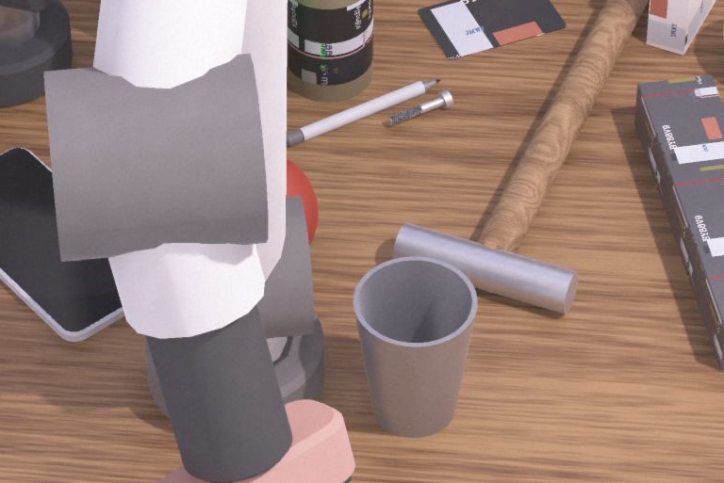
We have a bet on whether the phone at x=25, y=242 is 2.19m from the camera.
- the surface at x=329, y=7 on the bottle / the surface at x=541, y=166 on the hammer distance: 0.17m
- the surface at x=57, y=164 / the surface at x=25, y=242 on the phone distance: 0.66m
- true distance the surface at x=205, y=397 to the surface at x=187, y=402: 0.01m
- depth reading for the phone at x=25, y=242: 1.9m
